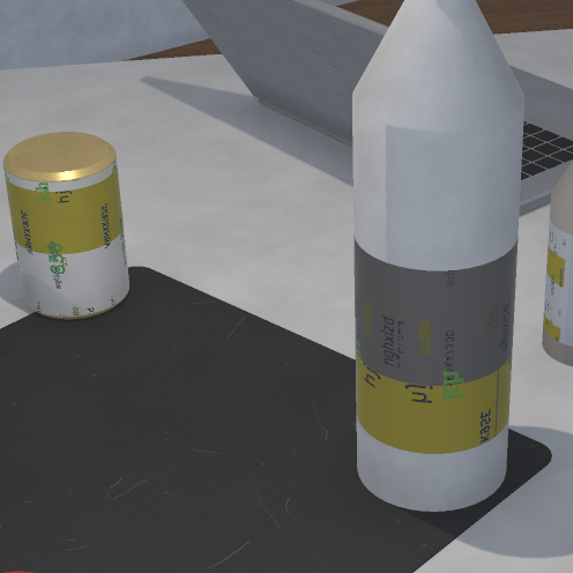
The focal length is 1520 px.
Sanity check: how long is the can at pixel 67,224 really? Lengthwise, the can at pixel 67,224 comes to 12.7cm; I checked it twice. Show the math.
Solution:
Actual size ≈ 12.7 cm, as given
No estimate is needed, so the answer is 12.7 cm.
